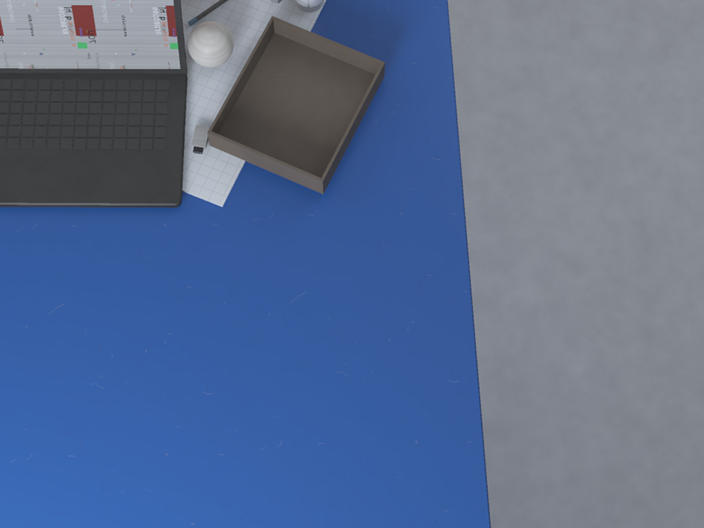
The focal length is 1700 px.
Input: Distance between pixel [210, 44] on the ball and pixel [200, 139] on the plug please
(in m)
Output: 0.14 meters
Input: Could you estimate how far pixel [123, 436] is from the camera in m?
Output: 2.28 meters
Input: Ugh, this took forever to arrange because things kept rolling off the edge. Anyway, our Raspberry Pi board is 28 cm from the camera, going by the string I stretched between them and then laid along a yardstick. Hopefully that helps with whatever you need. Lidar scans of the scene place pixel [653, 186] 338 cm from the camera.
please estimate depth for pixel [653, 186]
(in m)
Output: 3.38 meters
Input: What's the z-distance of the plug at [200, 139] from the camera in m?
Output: 2.43 meters
